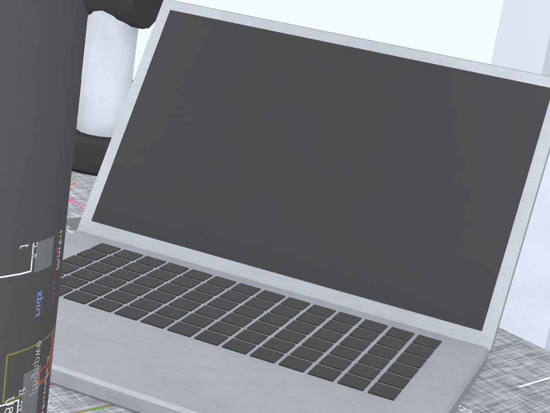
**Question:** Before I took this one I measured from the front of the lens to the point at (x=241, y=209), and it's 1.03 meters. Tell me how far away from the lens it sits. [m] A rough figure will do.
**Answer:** 1.03 meters

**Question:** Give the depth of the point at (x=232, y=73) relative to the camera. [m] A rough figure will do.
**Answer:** 1.07 meters

